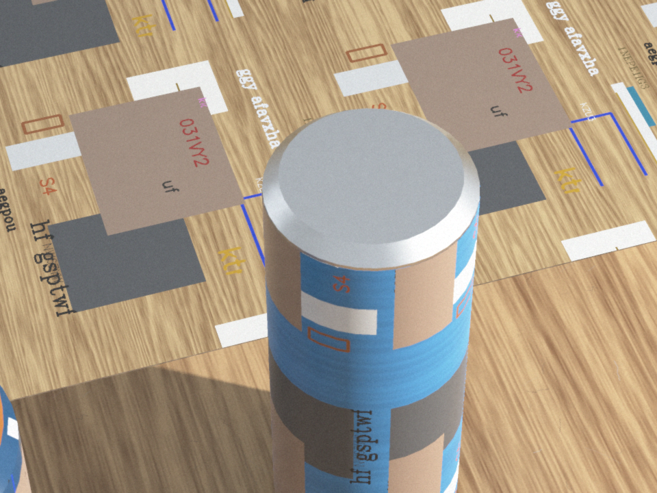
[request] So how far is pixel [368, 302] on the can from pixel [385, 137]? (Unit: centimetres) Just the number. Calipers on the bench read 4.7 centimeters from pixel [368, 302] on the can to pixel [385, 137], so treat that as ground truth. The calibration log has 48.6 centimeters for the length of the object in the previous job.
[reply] 4.7
